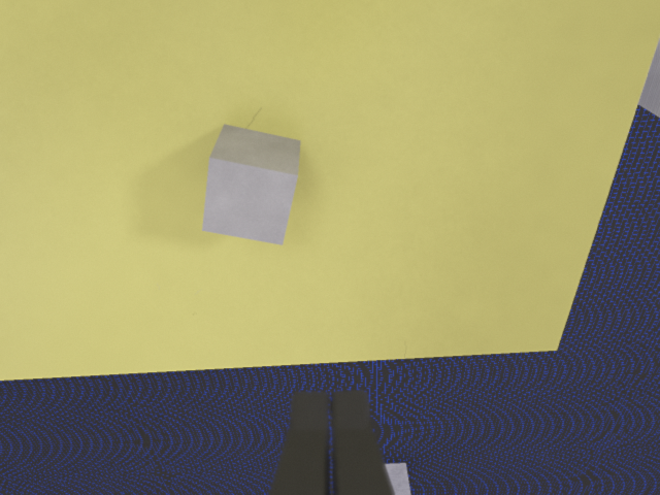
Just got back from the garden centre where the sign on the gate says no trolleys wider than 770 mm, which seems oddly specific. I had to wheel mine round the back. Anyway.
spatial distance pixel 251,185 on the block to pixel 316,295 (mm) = 108
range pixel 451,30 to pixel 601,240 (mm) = 1202
